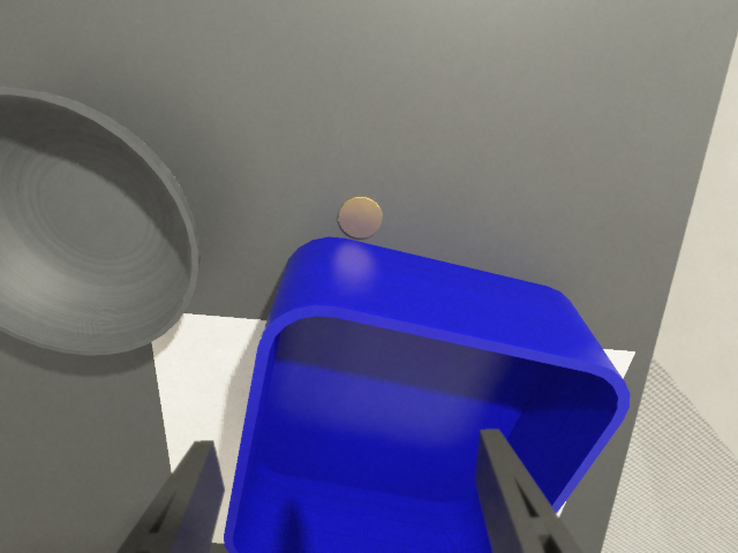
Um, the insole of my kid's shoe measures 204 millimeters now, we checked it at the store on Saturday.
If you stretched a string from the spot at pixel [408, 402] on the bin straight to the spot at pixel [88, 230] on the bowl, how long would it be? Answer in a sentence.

A straight line from the spot at pixel [408, 402] on the bin to the spot at pixel [88, 230] on the bowl would be 229 millimeters long.

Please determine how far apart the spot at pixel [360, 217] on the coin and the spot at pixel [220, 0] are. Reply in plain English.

Straight-line distance, the spot at pixel [360, 217] on the coin to the spot at pixel [220, 0]: 123 millimeters.

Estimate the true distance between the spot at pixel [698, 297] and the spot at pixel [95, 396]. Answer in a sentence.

Measured point to point, the spot at pixel [698, 297] and the spot at pixel [95, 396] are 877 millimeters apart.

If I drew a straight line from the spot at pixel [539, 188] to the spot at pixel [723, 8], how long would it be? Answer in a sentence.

Between the spot at pixel [539, 188] and the spot at pixel [723, 8], the distance is 111 millimeters.

